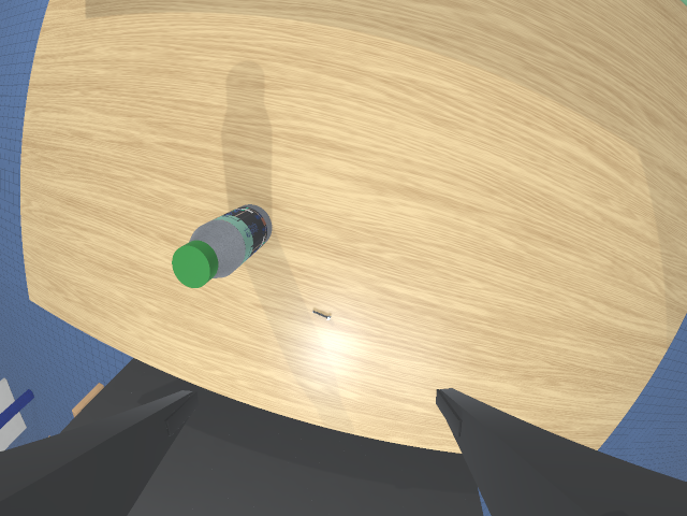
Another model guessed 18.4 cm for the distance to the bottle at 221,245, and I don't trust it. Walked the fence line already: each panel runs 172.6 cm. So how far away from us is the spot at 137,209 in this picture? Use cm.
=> 32.8
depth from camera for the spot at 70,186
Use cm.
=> 32.8
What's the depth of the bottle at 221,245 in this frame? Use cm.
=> 22.7
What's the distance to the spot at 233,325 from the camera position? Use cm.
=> 36
